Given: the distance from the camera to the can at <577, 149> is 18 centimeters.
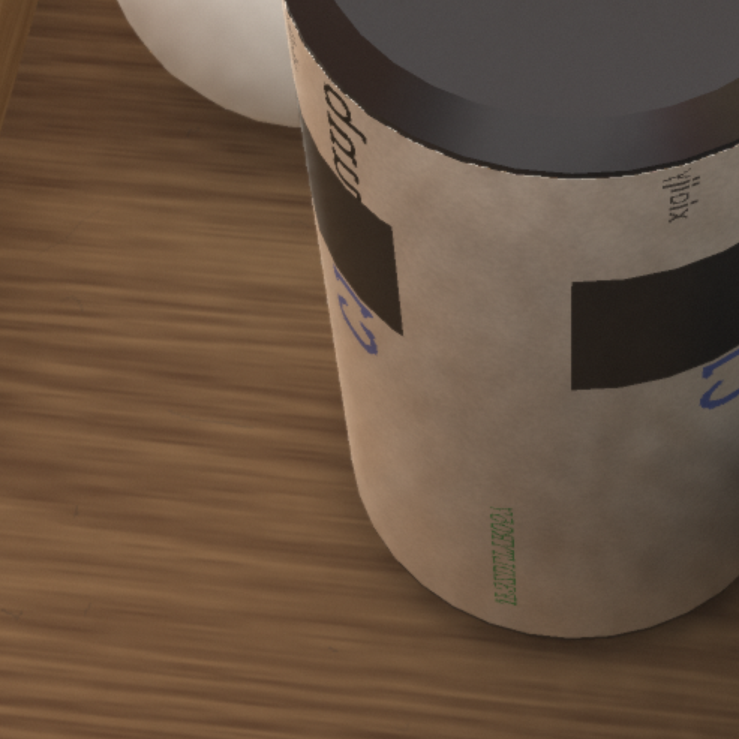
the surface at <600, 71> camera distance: 18.1 centimeters
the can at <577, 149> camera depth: 18 centimeters
